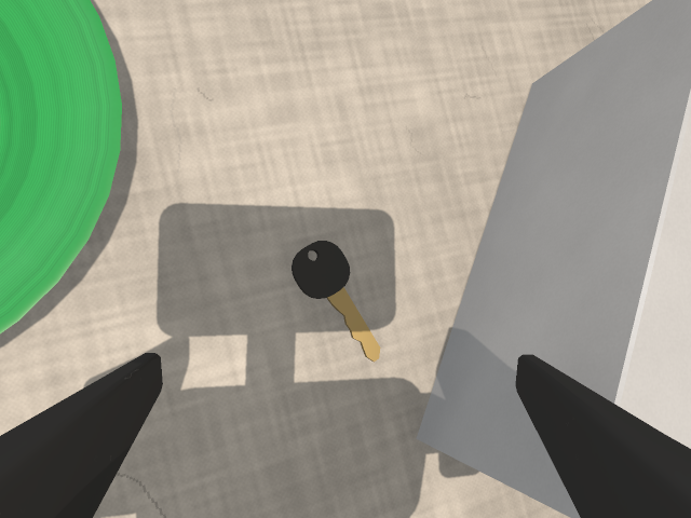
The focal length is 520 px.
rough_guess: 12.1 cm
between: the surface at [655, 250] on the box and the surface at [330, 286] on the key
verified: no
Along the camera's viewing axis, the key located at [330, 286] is 18.5 cm out.
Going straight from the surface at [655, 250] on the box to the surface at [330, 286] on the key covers 10.2 cm.
